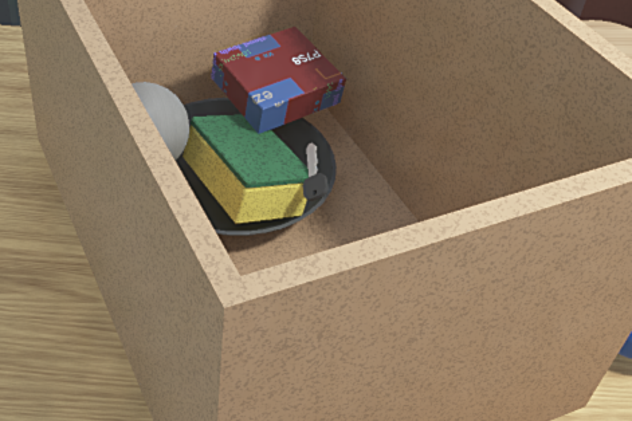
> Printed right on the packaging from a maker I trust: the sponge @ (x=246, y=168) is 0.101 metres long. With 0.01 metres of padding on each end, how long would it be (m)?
0.121 metres
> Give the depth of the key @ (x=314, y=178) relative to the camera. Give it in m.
0.571 metres
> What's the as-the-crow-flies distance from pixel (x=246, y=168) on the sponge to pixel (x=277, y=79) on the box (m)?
0.083 metres
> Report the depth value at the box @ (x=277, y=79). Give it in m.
0.614 metres
